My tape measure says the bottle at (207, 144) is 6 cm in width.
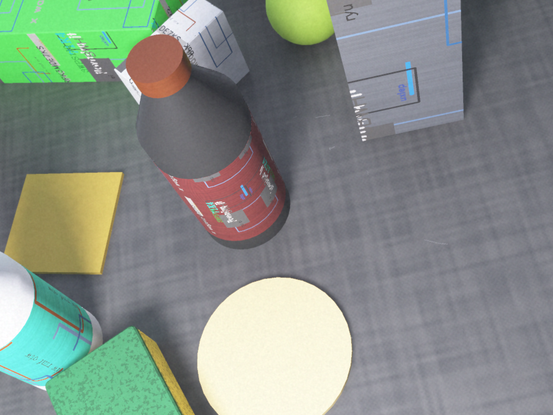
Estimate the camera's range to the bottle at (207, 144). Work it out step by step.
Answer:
Real size = 6.0 cm (your figure)
Edges: (156, 165), (252, 116)
Size in the image = √((252 - 156)² + (165 - 116)²) = 108 px
Focal length ≈ 740 px
Distance = focal length × real size / size in the image = 740 × 6.0 / 108 = 41.1 cm
